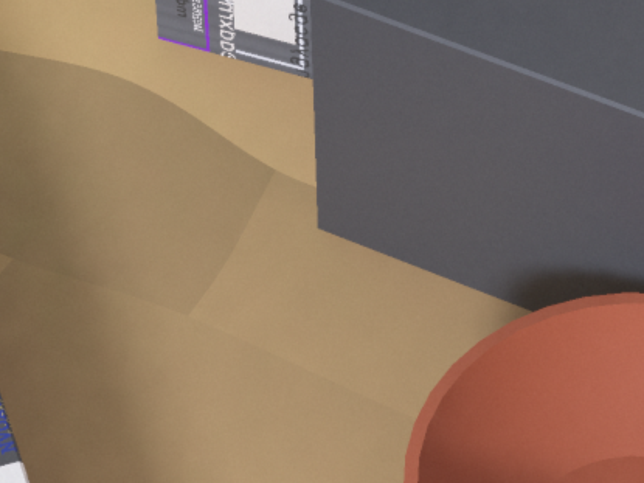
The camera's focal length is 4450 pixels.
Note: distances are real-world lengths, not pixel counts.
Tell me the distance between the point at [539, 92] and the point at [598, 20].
2.1 cm
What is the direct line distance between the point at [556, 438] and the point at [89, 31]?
17 cm
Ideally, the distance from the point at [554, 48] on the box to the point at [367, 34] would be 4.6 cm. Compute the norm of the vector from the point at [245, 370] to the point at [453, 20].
10 cm
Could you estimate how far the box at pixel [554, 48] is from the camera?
96.2 cm
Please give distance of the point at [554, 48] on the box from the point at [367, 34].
4.3 cm
